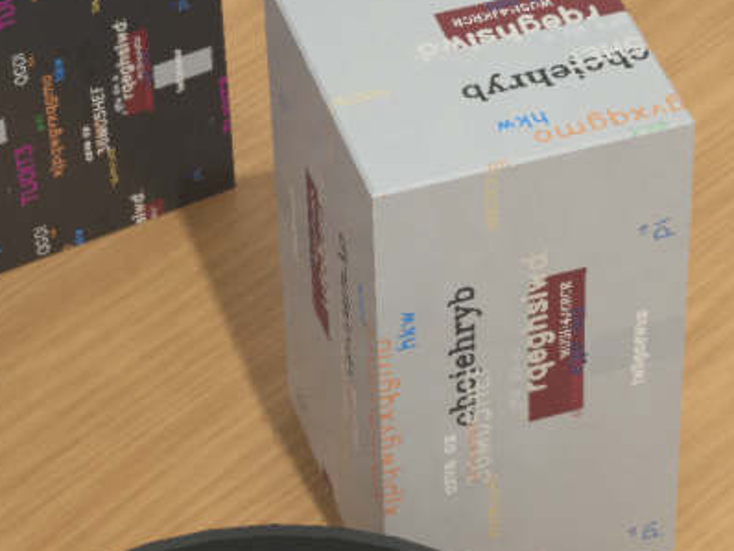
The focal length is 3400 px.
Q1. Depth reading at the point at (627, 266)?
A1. about 66.7 cm

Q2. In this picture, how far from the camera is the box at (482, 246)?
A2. about 65.1 cm

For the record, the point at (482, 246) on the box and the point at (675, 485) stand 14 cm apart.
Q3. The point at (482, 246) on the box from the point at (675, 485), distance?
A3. 14 cm

